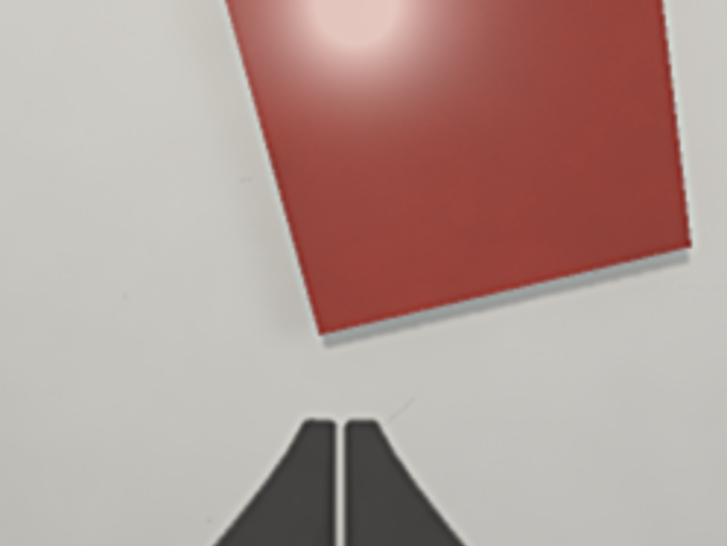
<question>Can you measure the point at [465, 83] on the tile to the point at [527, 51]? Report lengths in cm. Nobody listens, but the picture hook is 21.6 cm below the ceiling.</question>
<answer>1.6 cm</answer>
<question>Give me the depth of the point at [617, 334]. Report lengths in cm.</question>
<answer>25.1 cm</answer>
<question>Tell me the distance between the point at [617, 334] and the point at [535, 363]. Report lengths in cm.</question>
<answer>2.4 cm</answer>
